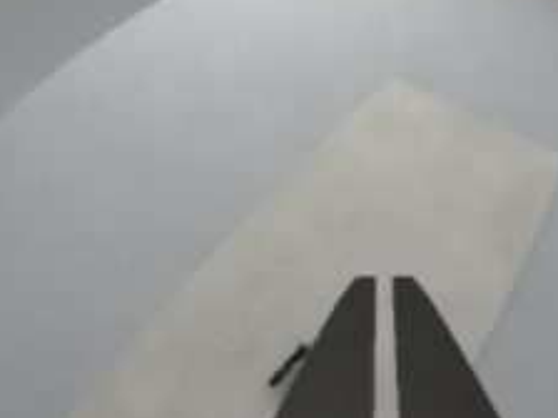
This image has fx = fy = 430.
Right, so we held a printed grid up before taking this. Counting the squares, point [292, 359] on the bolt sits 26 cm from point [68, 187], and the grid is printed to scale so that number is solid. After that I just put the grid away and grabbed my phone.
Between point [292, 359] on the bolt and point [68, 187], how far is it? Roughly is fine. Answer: 26 cm
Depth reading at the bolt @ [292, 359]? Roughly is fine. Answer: ~25 cm
